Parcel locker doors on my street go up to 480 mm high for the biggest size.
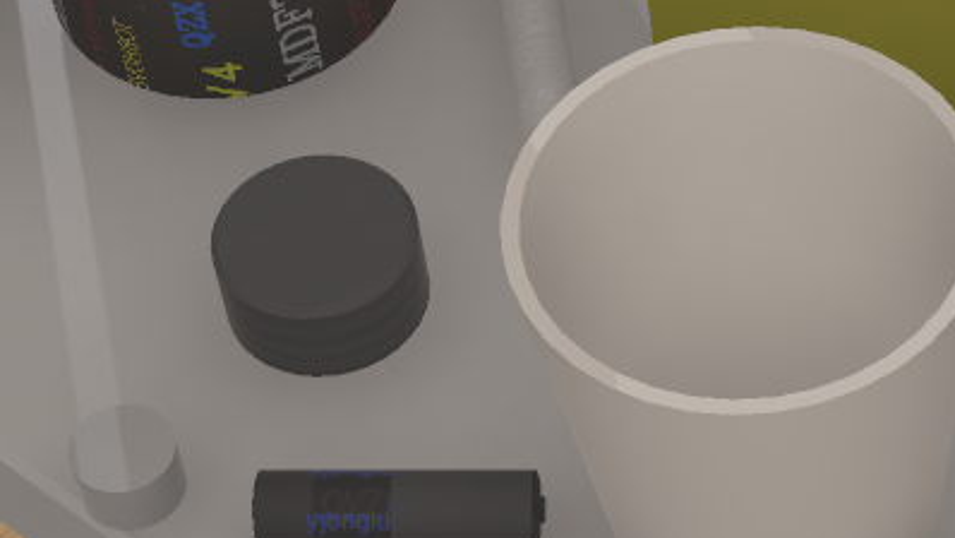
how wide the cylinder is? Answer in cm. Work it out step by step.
Distance from the camera ≈ 84.0 cm
Opposite edges: (220, 285), (420, 245)
Apparent size = sqrt((420 - 220)^2 + (285 - 245)^2) = 204 px
Focal length ≈ 4620 px
True size = distance from the camera * apparent size / focal length = 84.0 * 204 / 4620 = 3.7 cm
